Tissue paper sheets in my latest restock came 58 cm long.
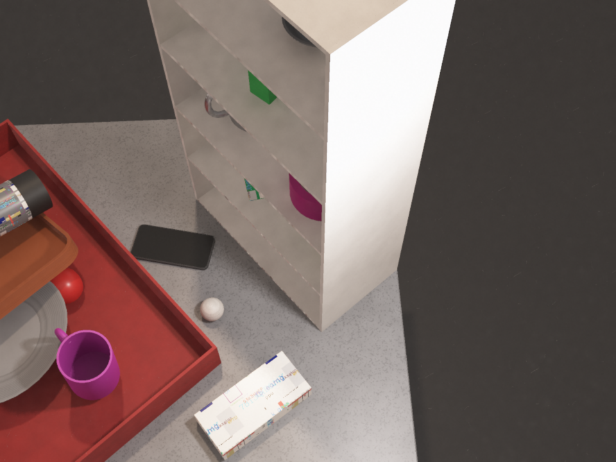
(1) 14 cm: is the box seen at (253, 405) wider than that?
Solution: no
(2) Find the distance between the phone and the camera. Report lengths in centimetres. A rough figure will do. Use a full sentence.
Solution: The camera sees the phone at a depth of 144 cm.
